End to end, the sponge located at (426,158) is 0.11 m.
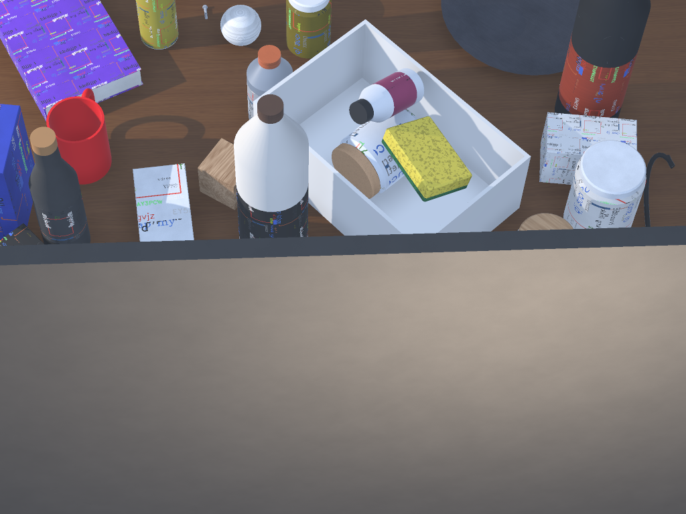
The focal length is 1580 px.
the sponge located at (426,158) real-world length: 0.11 m
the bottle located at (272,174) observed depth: 1.82 m
